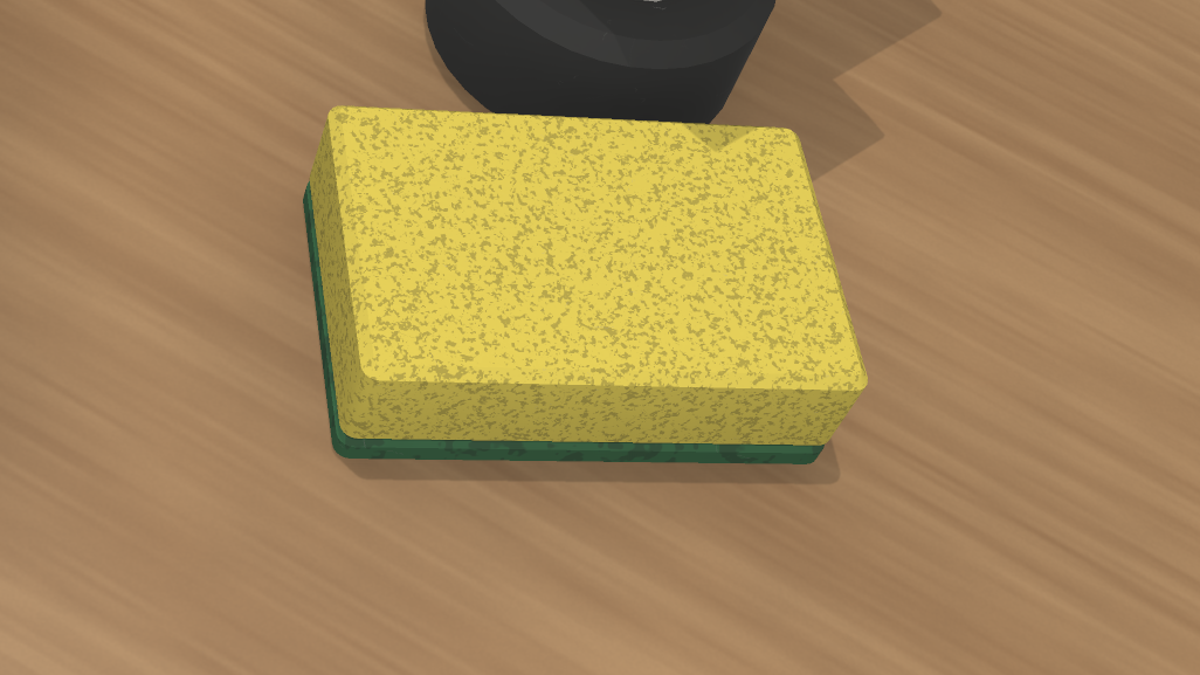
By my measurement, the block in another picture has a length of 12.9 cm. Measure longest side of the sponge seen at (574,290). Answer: 10 cm.
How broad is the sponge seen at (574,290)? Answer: 6.7 cm.
